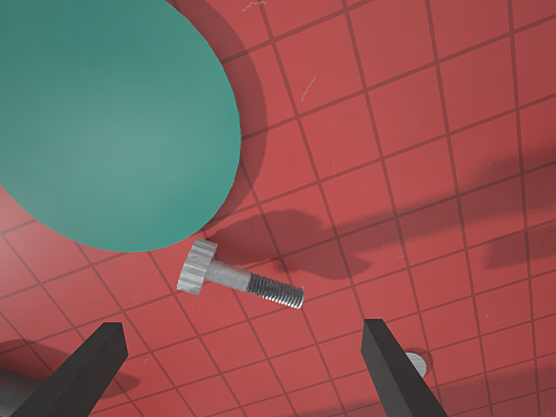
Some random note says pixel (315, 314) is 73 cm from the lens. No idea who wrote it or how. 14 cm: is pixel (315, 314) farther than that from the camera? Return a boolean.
False
